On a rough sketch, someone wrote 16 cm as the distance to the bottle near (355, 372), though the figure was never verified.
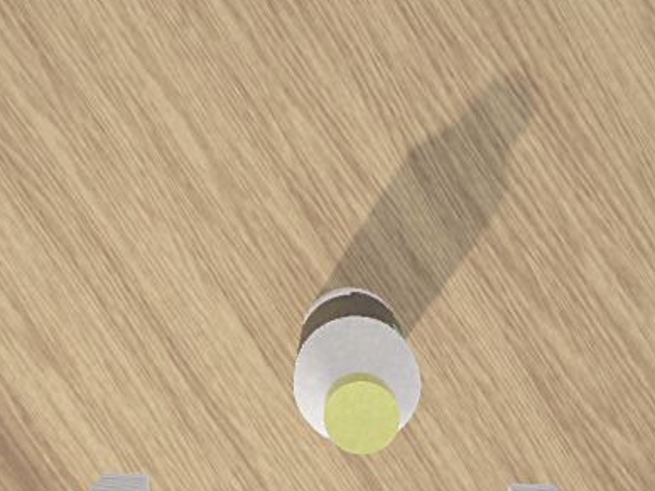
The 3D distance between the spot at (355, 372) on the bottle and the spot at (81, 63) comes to 25 cm.
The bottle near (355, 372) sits 28 cm from the camera.
